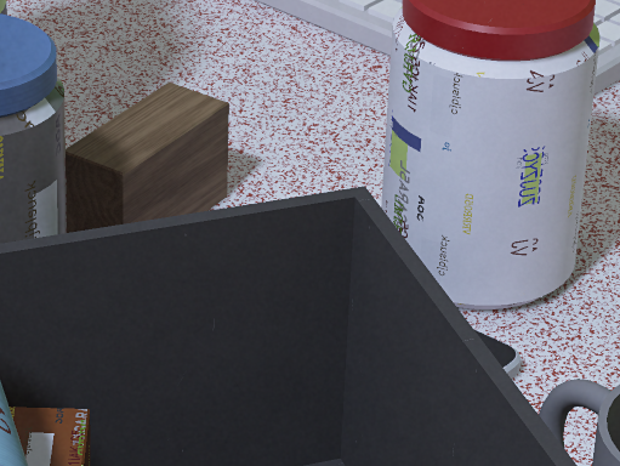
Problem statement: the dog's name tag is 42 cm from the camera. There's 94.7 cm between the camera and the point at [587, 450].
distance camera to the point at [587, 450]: 94.7 cm
